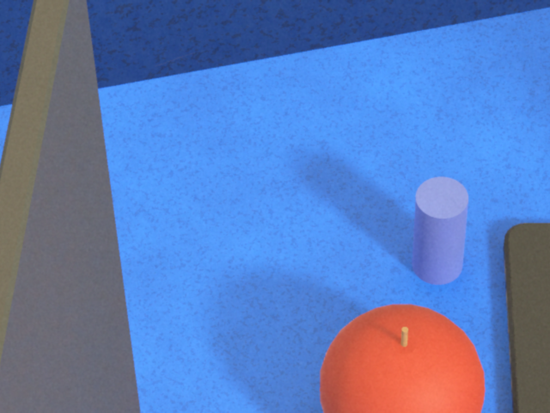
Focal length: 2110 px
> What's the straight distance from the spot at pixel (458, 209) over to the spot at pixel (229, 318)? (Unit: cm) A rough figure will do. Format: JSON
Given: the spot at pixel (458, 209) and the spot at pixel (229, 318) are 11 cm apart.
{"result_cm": 11}
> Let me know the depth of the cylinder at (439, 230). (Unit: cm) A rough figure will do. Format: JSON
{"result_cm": 88}
